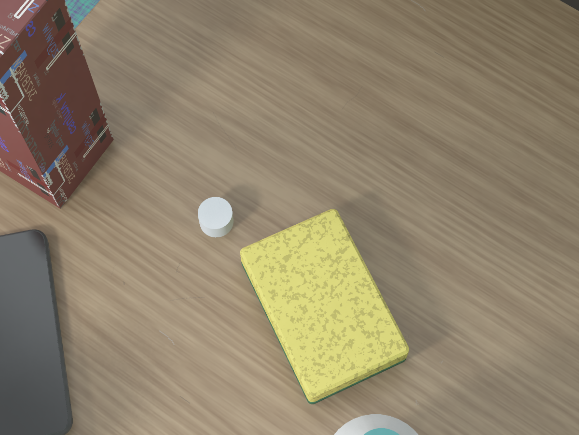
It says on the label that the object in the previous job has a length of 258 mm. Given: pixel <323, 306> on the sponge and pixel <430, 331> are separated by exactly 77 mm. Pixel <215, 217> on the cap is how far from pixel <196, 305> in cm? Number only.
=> 6.2
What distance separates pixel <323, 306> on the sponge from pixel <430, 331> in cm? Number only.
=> 7.7
